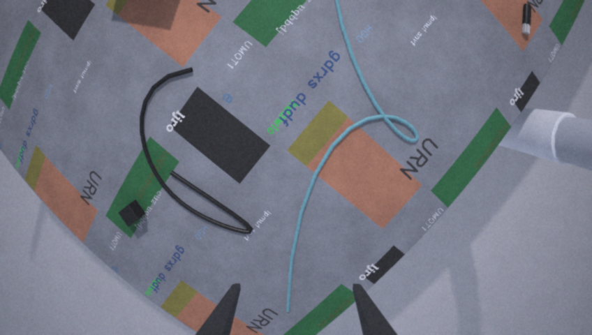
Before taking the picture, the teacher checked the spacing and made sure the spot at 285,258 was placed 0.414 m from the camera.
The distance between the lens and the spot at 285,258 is 0.414 m.
